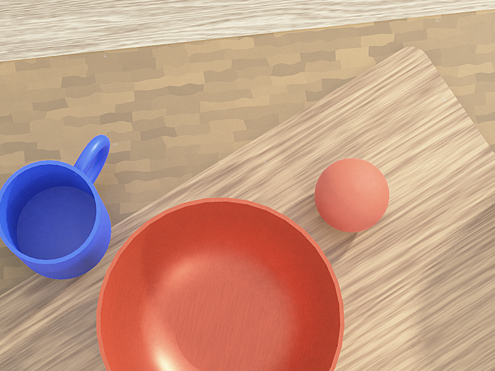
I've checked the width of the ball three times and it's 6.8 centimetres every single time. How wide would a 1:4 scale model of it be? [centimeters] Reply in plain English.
It works out to 1.7 centimetres.
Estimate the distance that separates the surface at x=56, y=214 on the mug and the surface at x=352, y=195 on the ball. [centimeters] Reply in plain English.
28.6 centimetres
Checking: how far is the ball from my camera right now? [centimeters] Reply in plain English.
The camera is 115.6 centimetres from the ball.
